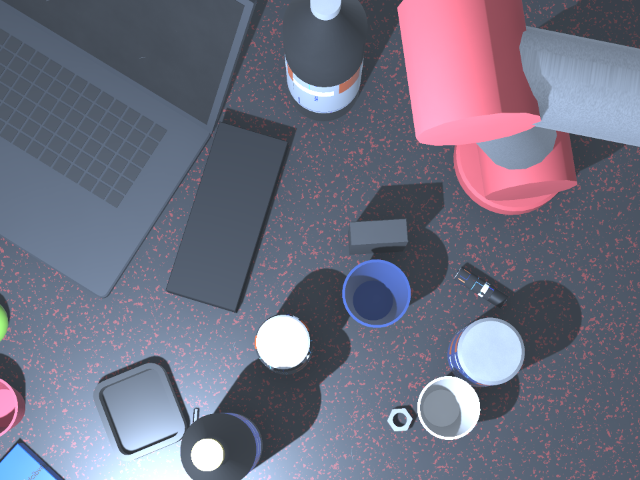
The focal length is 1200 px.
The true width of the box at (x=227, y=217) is 9 cm.
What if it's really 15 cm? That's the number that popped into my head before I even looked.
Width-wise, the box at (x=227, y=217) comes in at 9 cm.
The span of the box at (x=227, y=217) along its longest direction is 21 cm.
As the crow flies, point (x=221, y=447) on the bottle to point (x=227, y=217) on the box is 37 cm.
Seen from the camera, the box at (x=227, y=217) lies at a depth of 142 cm.
